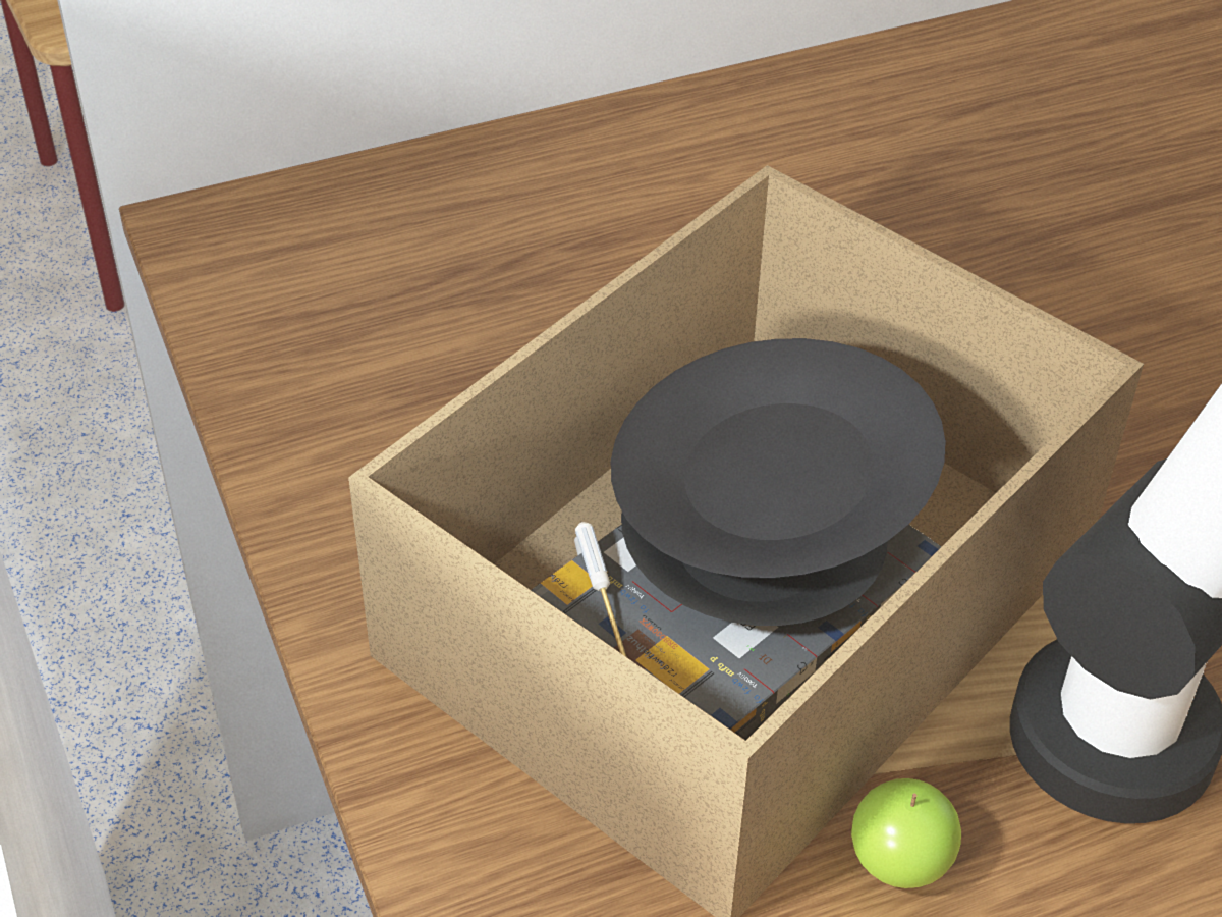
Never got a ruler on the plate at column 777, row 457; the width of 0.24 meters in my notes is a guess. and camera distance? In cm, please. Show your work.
Physical span ≈ 21.1 cm
Edge pixels: (611, 457), (944, 457)
Span in pixels = 944 - 611 = 333 px
Focal length ≈ 1960 px
Depth = focal length × physical span / span in pixels = 1960 × 21.1 / 333 = 124.2 cm
